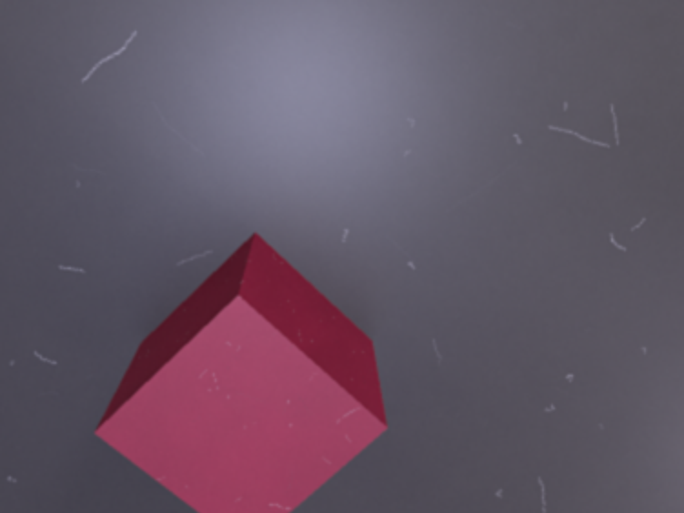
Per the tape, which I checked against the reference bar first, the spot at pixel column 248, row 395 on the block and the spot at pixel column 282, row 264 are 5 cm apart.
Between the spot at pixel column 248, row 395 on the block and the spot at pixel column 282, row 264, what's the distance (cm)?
Based on your figure, 5 cm.
